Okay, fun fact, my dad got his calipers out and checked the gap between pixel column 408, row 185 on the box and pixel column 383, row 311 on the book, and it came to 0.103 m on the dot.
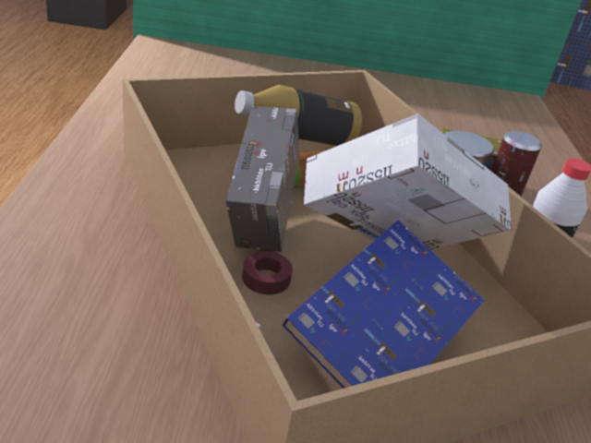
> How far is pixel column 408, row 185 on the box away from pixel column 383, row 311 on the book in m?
0.103 m
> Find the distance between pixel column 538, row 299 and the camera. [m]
0.586 m
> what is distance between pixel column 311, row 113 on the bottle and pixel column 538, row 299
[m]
0.293 m
